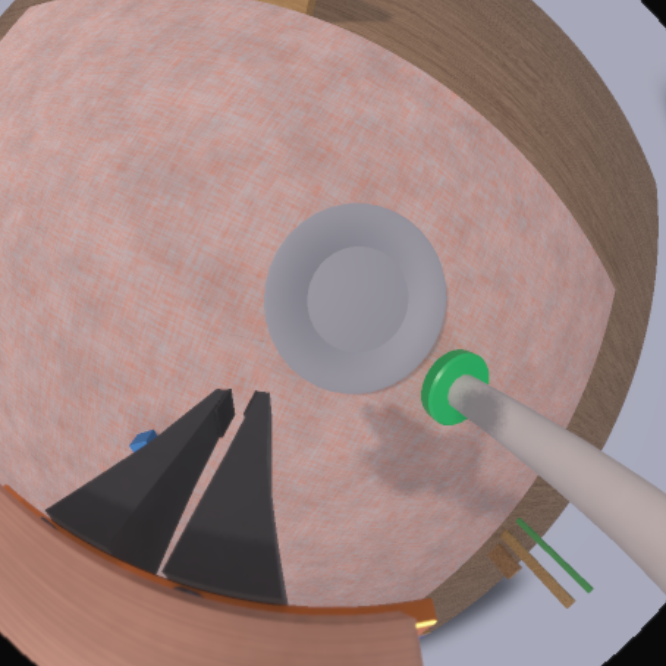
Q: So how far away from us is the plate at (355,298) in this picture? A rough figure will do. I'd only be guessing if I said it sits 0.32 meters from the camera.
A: 0.26 meters
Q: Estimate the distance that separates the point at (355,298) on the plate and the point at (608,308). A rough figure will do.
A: 0.58 meters
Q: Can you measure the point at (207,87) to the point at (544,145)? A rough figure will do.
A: 2.15 meters
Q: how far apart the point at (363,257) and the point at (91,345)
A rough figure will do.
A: 0.29 meters
